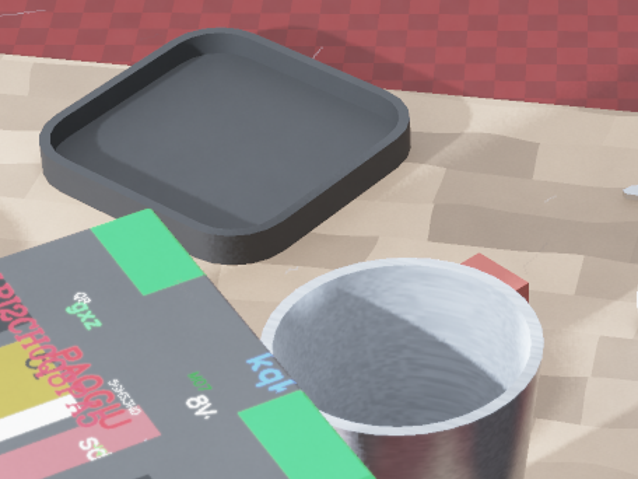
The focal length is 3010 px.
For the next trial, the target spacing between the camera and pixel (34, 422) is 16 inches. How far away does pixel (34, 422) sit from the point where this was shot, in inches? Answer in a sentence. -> It's roughly 21.9 inches from the lens.
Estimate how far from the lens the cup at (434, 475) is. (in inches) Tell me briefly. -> Roughly 27.2 inches from the viewpoint.
